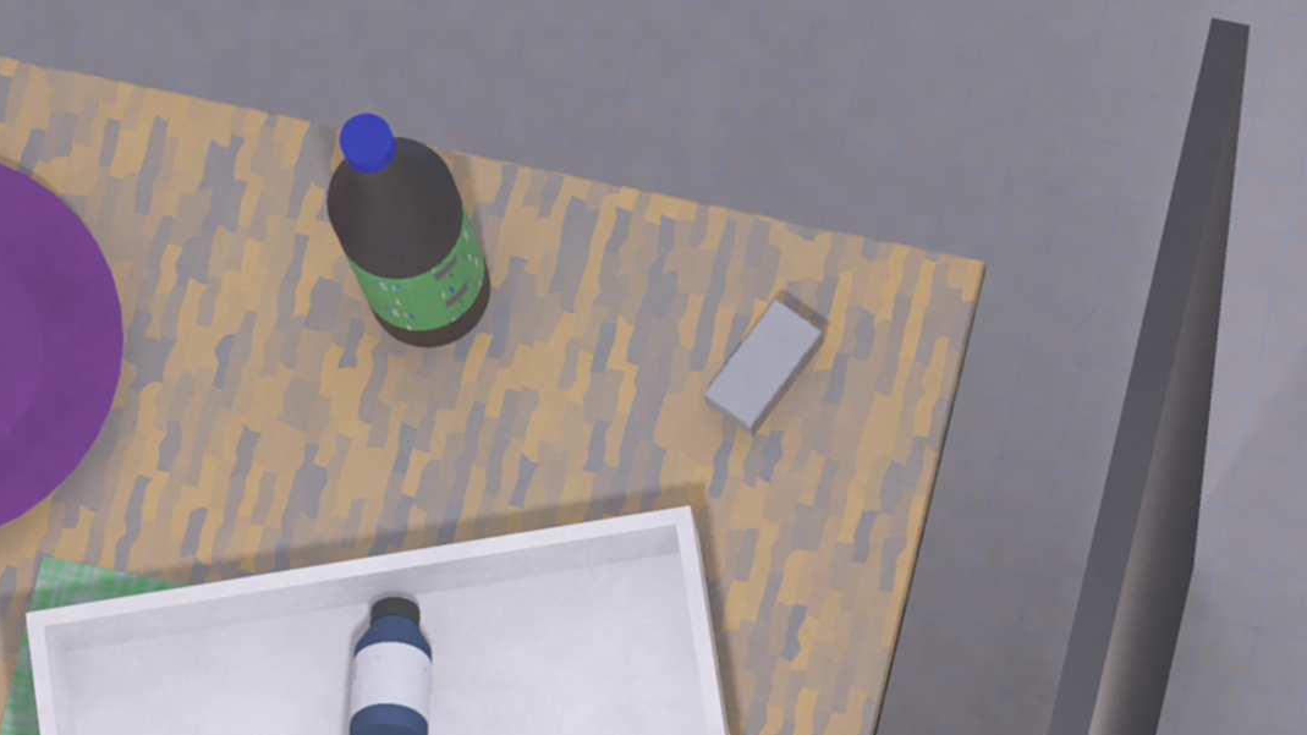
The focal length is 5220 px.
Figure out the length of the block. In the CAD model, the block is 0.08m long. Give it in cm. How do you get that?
Physical size ~ 8.0 cm (given)
So the length is 8.0 cm.
